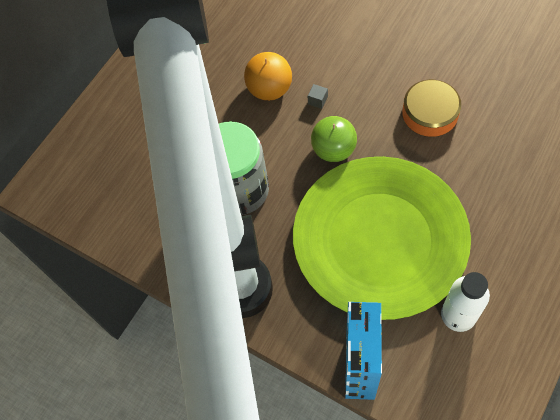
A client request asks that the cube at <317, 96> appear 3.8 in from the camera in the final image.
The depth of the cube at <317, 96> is 43.5 in.
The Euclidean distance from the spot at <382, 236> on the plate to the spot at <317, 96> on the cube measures 9.6 in.
